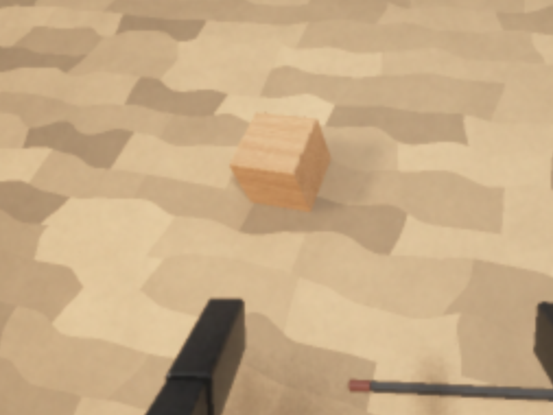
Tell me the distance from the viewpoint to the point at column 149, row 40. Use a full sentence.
Seen from the camera, the point at column 149, row 40 lies at a depth of 25.8 in.
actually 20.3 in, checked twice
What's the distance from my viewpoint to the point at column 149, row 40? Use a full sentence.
The range from the camera to the point at column 149, row 40 is 20.3 in.
